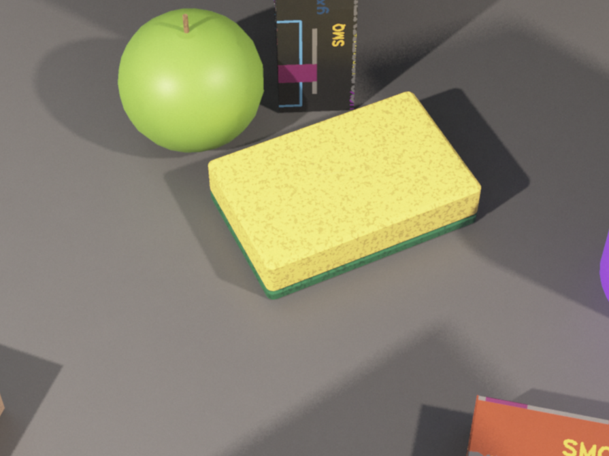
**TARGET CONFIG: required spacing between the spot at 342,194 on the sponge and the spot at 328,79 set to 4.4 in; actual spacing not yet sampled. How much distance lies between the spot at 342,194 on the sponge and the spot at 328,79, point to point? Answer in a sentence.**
The Euclidean distance from the spot at 342,194 on the sponge to the spot at 328,79 measures 3 in.

